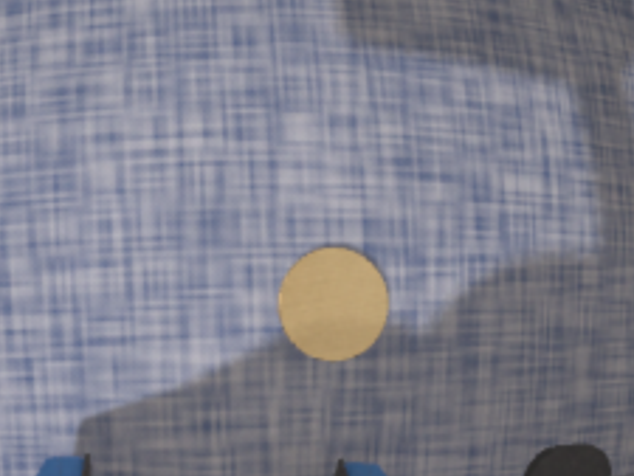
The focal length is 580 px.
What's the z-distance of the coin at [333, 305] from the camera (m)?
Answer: 0.107 m
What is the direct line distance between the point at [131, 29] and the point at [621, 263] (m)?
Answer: 0.114 m
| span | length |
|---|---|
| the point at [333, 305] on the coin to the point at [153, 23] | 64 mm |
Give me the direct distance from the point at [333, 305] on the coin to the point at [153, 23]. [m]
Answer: 0.064 m
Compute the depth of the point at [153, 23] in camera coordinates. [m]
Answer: 0.107 m
